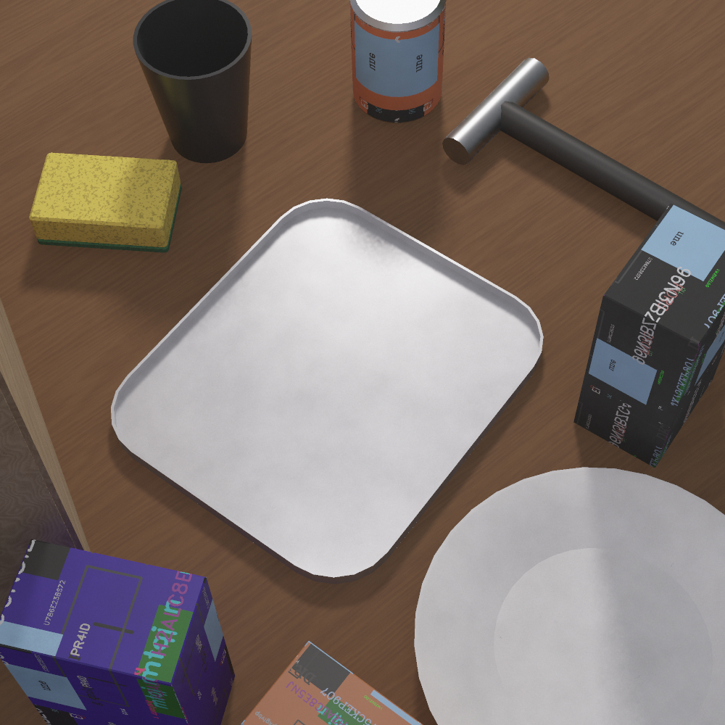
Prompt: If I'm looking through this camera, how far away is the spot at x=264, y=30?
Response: 1.171 metres

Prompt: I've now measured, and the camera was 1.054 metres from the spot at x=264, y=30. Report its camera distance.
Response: 1.054 metres

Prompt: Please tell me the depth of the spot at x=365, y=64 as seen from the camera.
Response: 0.958 metres

